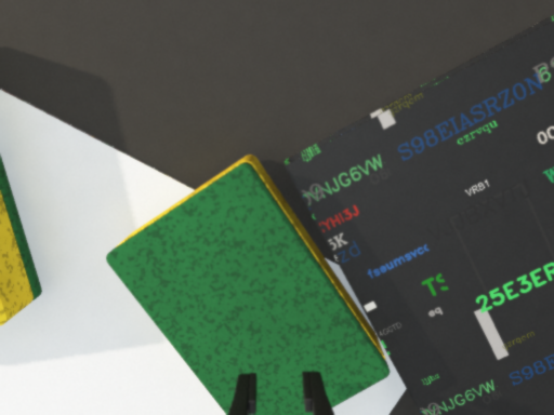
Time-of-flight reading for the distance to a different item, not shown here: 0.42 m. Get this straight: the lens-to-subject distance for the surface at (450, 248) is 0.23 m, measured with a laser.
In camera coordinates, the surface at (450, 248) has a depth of 0.23 m.
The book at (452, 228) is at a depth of 0.228 m.
